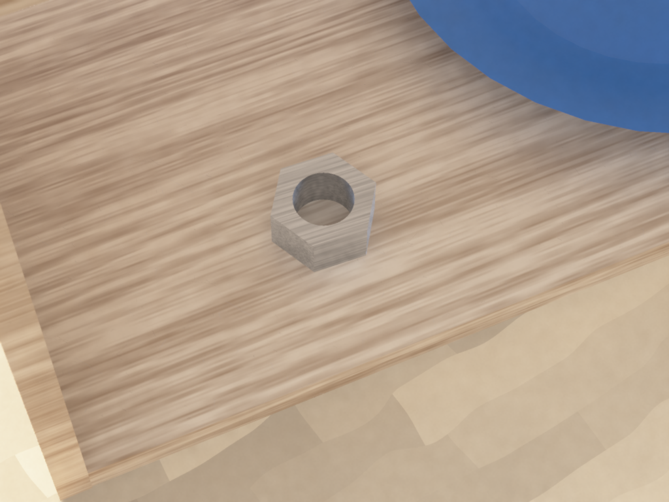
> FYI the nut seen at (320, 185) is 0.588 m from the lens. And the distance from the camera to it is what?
0.588 m
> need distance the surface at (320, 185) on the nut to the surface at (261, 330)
0.058 m
